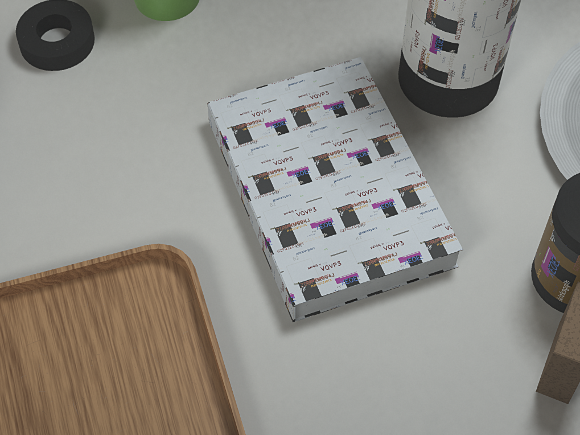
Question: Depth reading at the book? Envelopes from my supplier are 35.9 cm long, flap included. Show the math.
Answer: True size: about 14.3 cm
Edge pixels: (250, 219), (411, 152)
Apparent size = sqrt((411 - 250)^2 + (219 - 152)^2) = 174 px
Focal length: about 1160 px
Depth = focal length * true size / apparent size = 1160 * 14.3 / 174 = 95.3 cm
